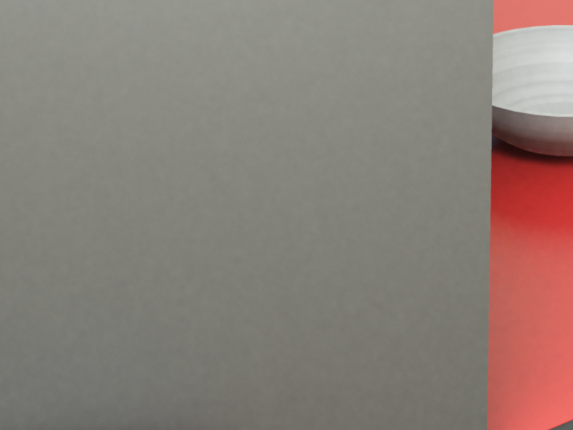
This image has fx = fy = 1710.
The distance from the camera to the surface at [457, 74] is 56.7 cm.
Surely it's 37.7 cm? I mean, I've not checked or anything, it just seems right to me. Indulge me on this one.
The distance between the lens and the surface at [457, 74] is 56.7 cm.
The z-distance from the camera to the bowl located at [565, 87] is 92.8 cm.
